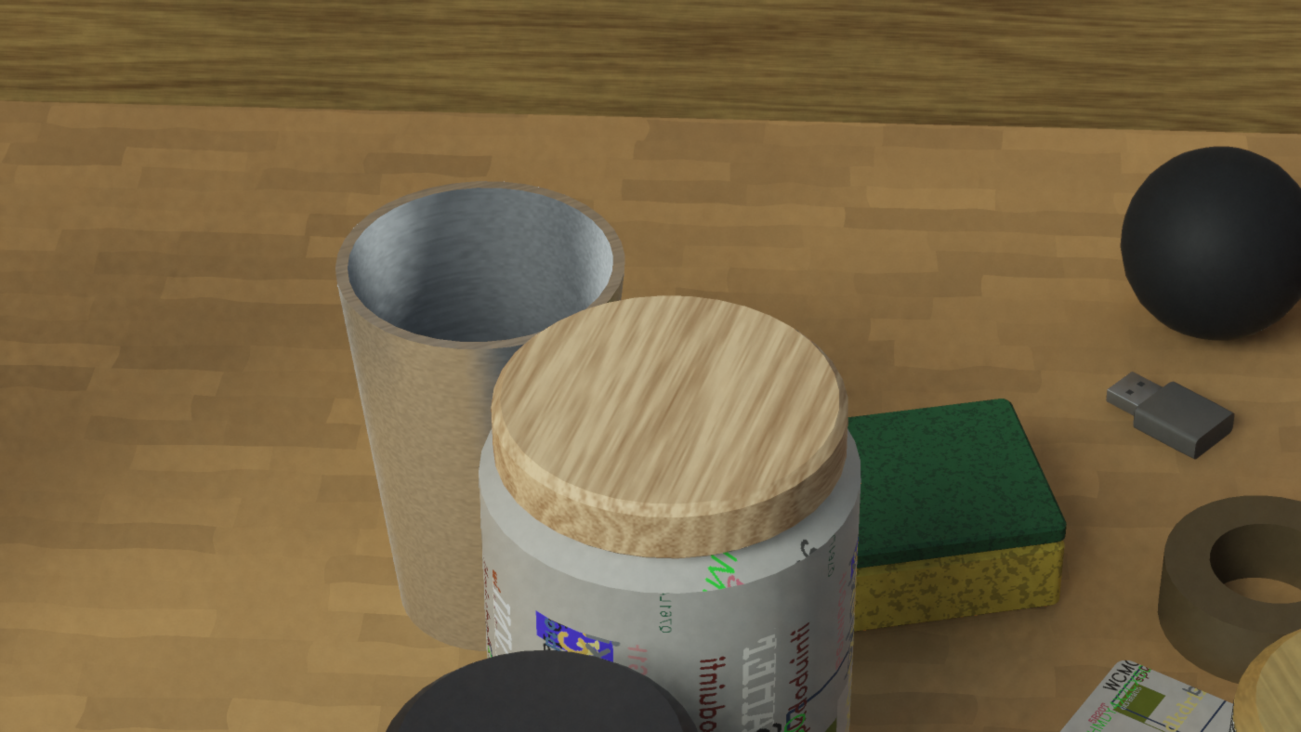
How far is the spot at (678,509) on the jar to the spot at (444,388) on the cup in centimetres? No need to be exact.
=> 13 cm
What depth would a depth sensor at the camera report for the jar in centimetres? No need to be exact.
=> 68 cm
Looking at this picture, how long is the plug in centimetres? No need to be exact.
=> 4 cm
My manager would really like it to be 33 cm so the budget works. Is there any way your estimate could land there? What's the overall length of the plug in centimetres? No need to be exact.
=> 4 cm
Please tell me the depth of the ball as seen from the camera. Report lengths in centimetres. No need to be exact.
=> 92 cm
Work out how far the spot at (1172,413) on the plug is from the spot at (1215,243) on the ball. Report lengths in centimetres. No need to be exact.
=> 5 cm
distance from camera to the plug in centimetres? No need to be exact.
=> 92 cm
